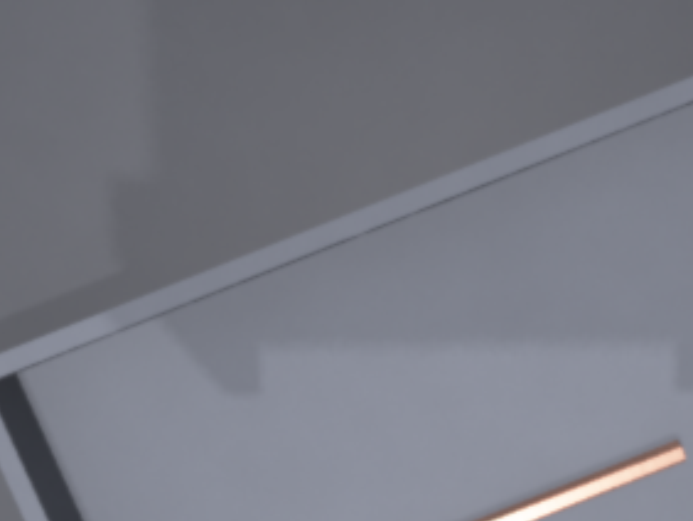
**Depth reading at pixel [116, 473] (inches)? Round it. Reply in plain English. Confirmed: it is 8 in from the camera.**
Using the given value, 8 in.

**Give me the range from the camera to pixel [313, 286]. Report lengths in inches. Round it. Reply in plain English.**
8 in from the camera.

